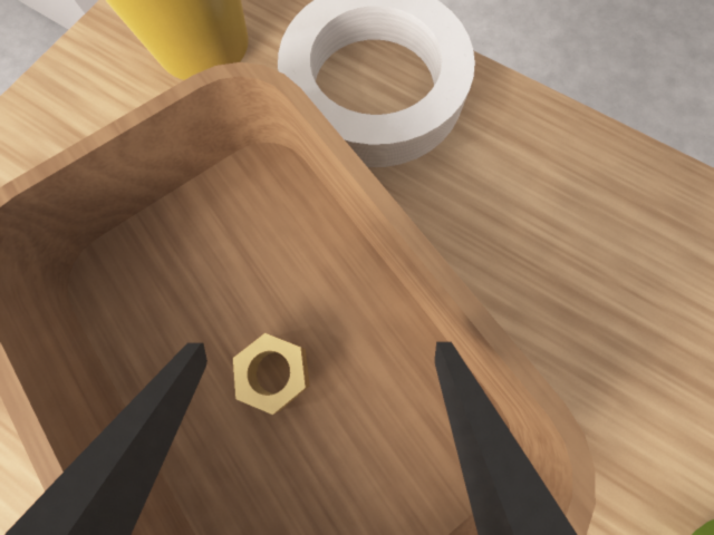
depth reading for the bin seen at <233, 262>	21 cm.
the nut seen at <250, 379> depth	18 cm.
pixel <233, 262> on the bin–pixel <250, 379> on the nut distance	7 cm.
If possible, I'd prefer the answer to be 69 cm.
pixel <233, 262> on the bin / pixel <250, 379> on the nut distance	7 cm.
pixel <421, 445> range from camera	18 cm.
